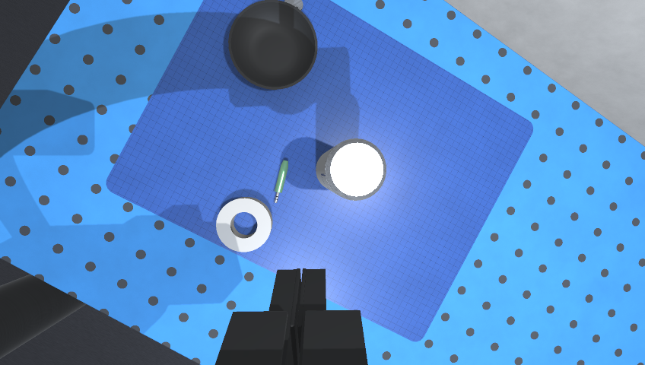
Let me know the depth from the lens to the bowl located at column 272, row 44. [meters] 0.361 m.
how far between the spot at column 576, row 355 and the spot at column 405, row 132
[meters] 0.408 m.
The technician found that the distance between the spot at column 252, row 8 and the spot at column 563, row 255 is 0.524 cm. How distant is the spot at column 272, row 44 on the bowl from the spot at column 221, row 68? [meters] 0.069 m.
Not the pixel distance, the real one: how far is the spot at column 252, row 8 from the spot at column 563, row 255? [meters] Roughly 0.524 m. The 0.524 cm figure must have the wrong number or unit.
